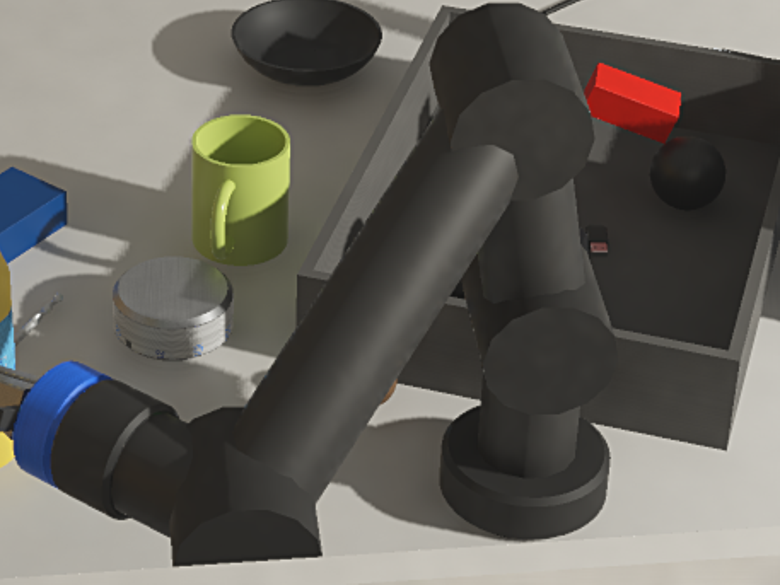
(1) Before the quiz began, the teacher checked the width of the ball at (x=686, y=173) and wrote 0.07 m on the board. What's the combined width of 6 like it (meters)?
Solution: 0.42 m
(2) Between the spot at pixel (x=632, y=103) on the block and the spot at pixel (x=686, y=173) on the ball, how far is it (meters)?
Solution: Approximately 0.09 m
